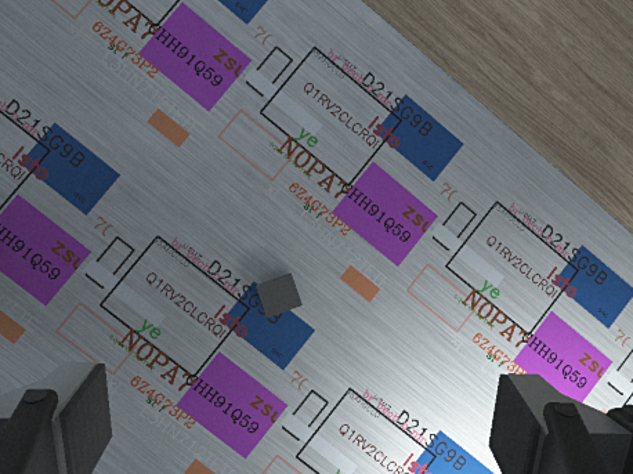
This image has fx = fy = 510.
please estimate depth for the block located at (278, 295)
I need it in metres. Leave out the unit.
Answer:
0.427
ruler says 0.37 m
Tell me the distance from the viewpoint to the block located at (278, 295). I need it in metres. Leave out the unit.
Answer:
0.37
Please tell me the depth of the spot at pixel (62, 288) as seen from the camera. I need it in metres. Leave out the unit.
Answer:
0.377
